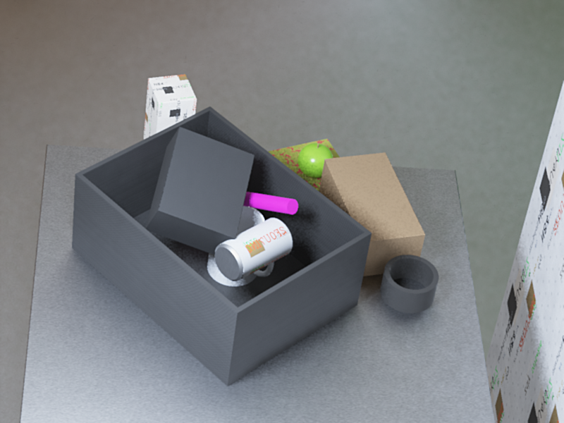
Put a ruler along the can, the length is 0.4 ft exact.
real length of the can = 0.4 ft.
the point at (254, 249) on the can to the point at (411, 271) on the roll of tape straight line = 1 ft.
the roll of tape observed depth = 9.3 ft.
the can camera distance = 8.7 ft.
